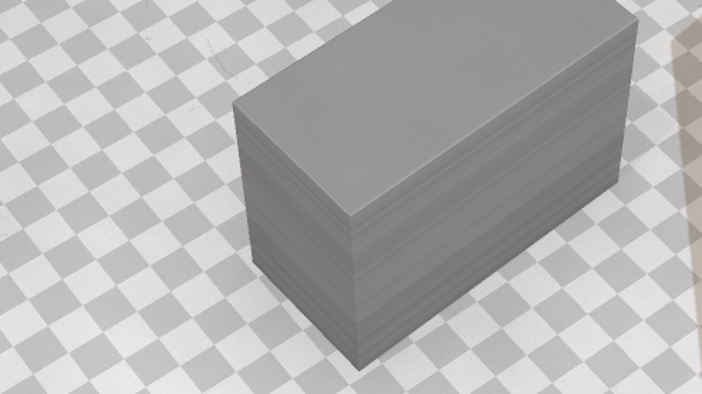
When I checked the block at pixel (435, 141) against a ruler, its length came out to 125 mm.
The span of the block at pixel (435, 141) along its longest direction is 125 mm.
